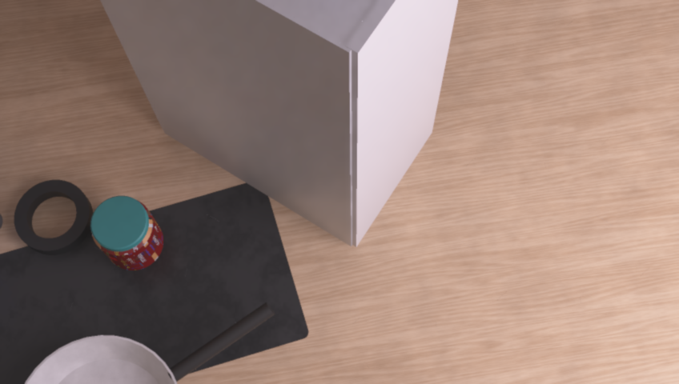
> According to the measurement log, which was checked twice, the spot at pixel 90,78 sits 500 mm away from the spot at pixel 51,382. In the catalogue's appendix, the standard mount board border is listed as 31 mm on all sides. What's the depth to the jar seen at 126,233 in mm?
1303 mm.
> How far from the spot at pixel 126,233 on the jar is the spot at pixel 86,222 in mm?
127 mm.
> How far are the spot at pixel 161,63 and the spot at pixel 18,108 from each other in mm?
436 mm.
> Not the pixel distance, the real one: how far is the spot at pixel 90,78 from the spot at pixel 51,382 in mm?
500 mm.
